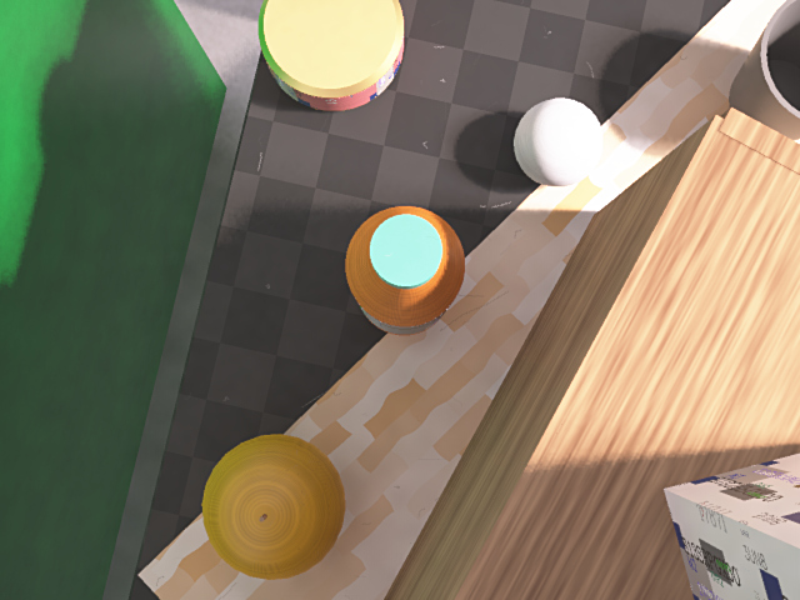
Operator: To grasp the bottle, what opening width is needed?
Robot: 5.6 cm.
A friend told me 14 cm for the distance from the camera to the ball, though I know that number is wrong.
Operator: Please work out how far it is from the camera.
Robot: 49.6 cm.
